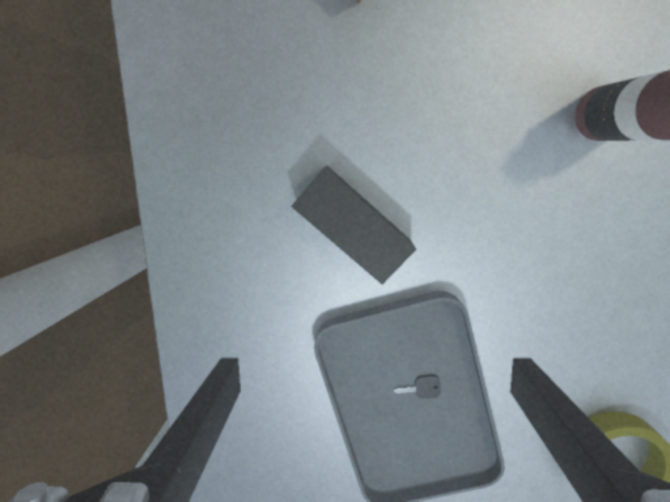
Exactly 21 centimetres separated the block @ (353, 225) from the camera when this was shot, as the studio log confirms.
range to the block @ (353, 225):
21 centimetres
